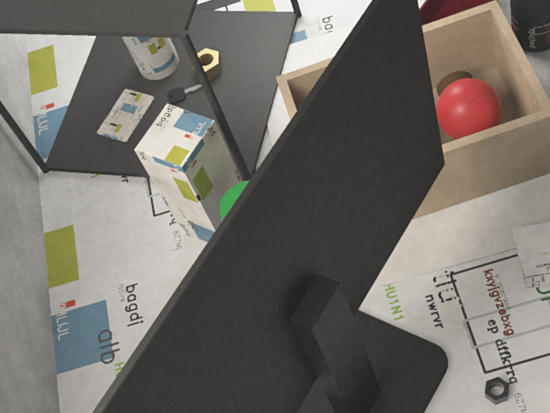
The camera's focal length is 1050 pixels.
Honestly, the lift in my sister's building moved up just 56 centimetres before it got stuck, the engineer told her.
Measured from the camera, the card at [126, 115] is 155 centimetres away.
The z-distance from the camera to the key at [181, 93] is 154 centimetres.
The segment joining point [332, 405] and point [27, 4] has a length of 60 centimetres.
